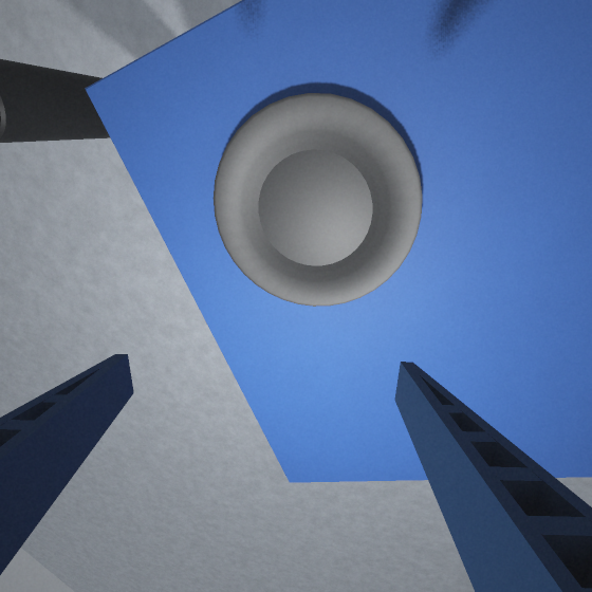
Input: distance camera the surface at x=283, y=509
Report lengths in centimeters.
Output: About 216.2 centimetres.
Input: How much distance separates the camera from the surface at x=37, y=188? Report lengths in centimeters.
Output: About 134.8 centimetres.
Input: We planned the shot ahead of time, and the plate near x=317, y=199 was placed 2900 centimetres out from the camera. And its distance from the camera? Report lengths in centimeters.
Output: Roughly 34.8 centimetres. The 2900 centimetres figure must have the wrong number or unit.
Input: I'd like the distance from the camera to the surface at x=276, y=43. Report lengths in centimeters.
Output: About 29.3 centimetres.
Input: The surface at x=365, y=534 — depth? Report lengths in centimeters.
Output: About 211.9 centimetres.
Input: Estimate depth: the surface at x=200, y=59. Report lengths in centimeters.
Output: About 31.1 centimetres.
